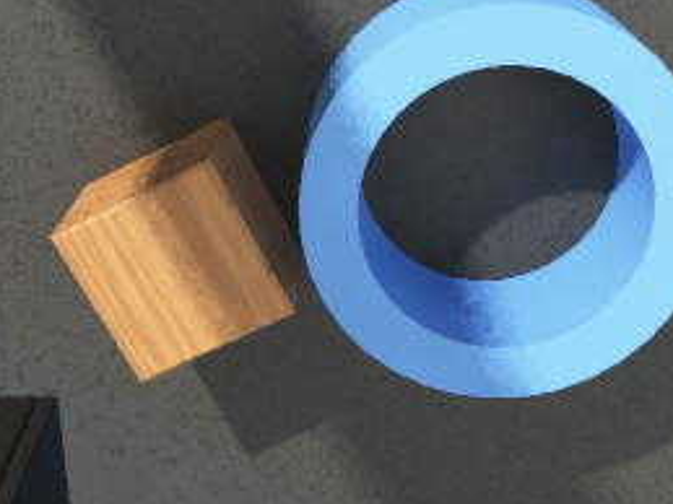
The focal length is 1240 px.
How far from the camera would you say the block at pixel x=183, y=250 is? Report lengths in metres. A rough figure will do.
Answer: 0.32 m.
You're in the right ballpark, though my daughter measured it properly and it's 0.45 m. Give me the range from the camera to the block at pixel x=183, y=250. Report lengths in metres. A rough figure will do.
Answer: 0.45 m.
